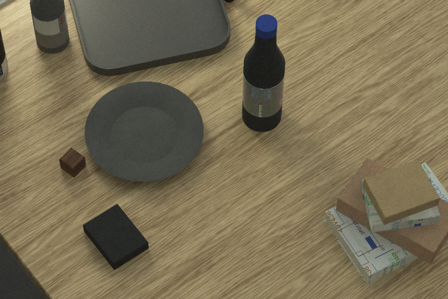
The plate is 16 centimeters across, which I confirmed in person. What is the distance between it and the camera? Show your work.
Real size ≈ 16.0 cm (as stated)
Opposite edges: (84, 131), (203, 131)
Size in the image = 203 − 84 = 119 px
Focal length ≈ 1430 px
Depth = focal length × real size ÷ size in the image = 1430 × 16.0 ÷ 119 = 192.3 cm
